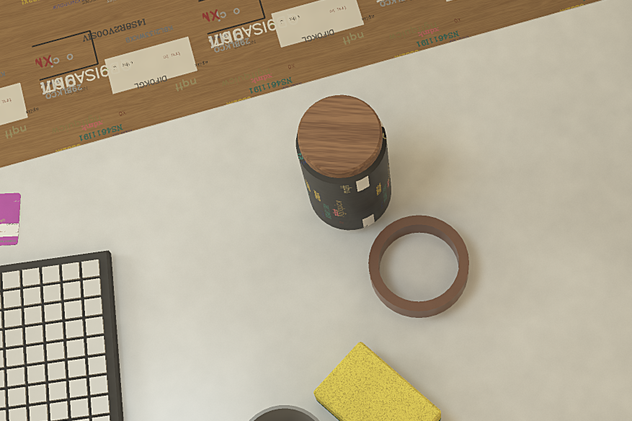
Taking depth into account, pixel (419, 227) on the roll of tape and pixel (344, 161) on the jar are 6 inches apart.
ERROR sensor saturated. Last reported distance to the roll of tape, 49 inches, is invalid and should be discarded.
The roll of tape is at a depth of 48 inches.
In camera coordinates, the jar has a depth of 43 inches.
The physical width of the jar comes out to 3 inches.
